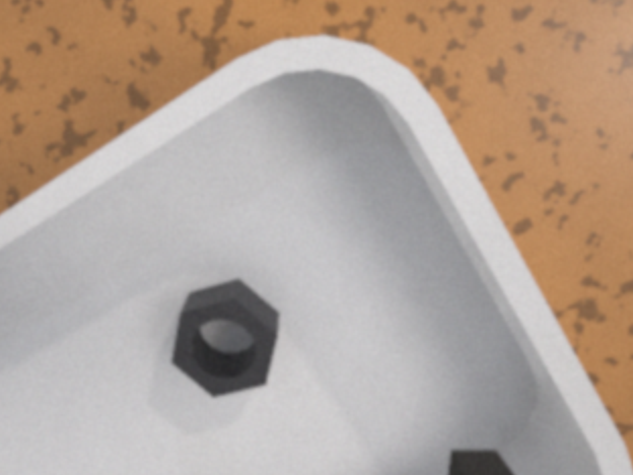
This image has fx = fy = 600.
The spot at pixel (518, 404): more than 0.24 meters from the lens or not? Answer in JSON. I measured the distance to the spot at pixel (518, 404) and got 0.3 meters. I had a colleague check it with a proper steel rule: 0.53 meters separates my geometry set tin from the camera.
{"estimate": true}
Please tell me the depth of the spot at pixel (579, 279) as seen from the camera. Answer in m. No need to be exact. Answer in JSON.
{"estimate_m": 0.29}
